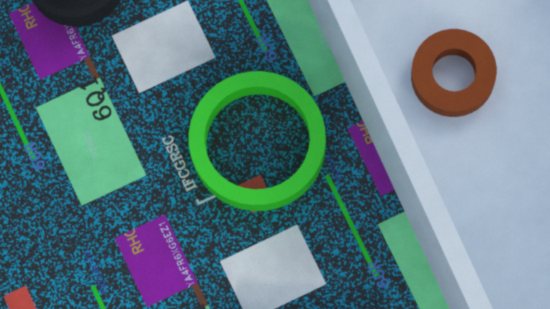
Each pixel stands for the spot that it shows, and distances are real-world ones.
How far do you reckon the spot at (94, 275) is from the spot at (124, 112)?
Estimated: 0.12 m.

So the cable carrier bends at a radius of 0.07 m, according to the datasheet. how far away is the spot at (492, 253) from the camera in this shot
The camera is 1.59 m from the spot at (492, 253).

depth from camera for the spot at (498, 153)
About 1.61 m.

